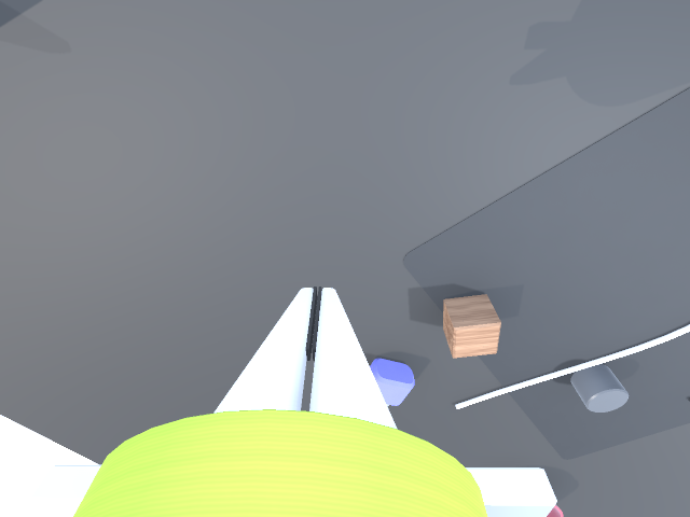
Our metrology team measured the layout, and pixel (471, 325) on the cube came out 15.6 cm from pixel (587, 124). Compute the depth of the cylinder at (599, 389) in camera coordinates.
The camera is 33.9 cm from the cylinder at (599, 389).

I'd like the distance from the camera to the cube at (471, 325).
It's 27.7 cm away.

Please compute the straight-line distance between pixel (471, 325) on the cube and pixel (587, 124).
15.6 cm

